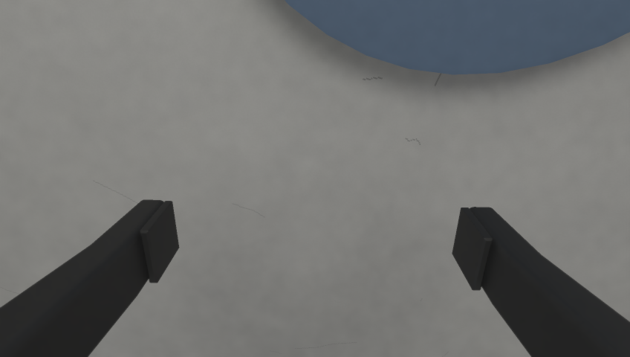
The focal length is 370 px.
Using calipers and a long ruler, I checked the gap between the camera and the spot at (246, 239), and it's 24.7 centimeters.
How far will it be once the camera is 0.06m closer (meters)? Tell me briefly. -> Going by the figure you gave, it's 0.187m.
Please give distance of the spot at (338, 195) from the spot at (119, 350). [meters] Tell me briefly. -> I get 0.284m.
